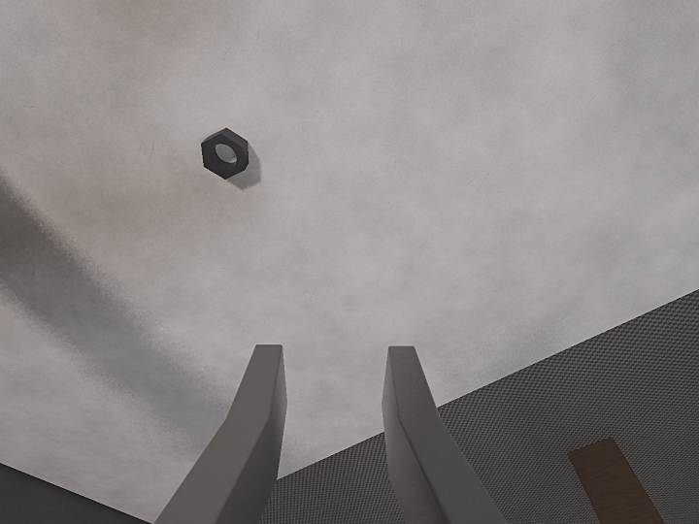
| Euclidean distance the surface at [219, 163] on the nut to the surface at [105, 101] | 0.074 metres |
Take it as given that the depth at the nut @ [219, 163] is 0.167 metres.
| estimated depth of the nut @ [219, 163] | 0.167 metres |
